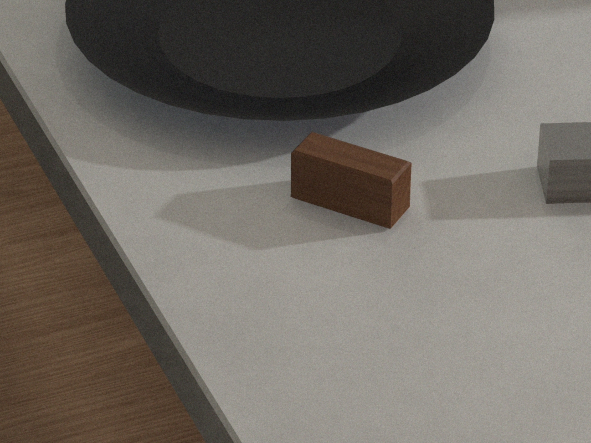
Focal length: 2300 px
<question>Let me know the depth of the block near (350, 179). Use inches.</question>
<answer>40</answer>
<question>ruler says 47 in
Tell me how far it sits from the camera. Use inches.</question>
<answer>47</answer>
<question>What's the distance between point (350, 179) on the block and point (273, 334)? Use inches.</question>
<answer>4.2</answer>
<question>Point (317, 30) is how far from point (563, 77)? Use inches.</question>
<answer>5.8</answer>
